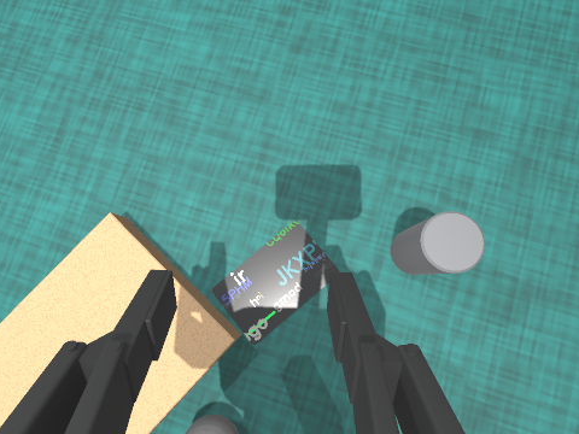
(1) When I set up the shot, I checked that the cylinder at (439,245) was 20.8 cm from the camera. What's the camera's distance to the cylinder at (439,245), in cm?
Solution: 20.8
